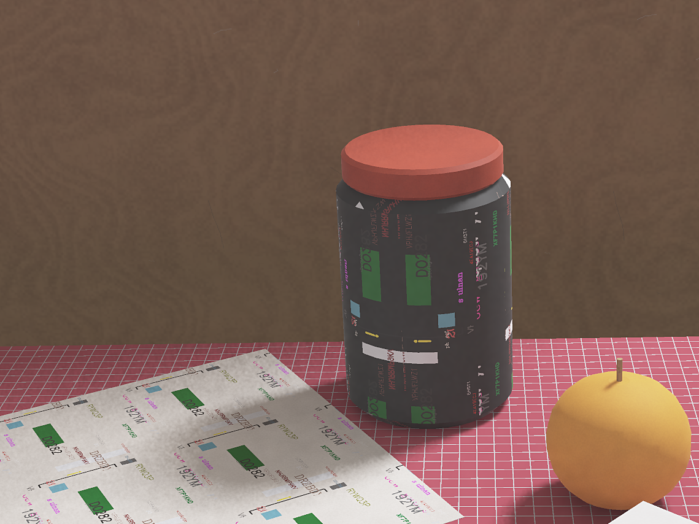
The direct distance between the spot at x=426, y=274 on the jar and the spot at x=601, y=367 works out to 141mm.
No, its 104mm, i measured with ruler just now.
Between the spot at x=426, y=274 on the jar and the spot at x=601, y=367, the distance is 104mm.
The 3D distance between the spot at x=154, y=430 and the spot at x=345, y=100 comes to 191mm.
